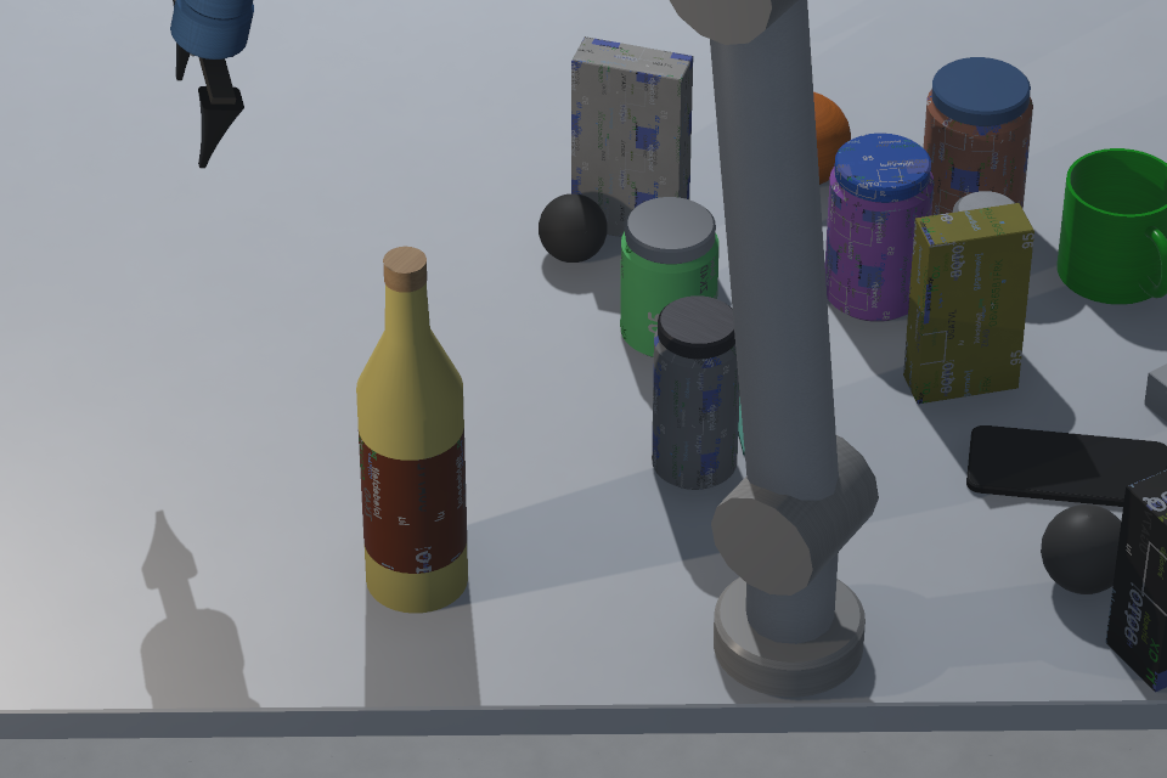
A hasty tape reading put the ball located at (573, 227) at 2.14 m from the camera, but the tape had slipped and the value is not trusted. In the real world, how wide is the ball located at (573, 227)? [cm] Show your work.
Distance ≈ 296.7 cm
Edge pixels: (539, 227), (607, 227)
Size in pixels = 607 - 539 = 68 px
Focal length ≈ 3640 px
Actual size = distance * size in pixels / focal length = 296.7 * 68 / 3640 = 5.5 cm
